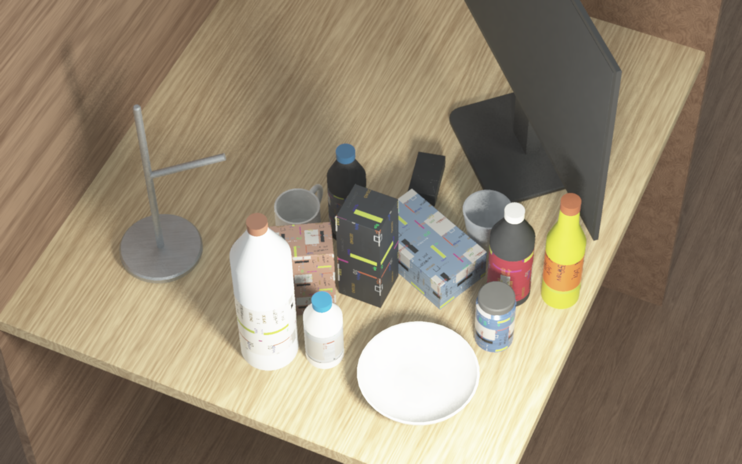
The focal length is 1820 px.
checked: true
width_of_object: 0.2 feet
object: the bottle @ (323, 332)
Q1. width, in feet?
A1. From what you told me, 0.2 feet.

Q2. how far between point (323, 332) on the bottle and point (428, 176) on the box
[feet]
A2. Straight line: 1.4 feet.

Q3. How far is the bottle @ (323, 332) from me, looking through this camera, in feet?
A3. 9.3 feet.

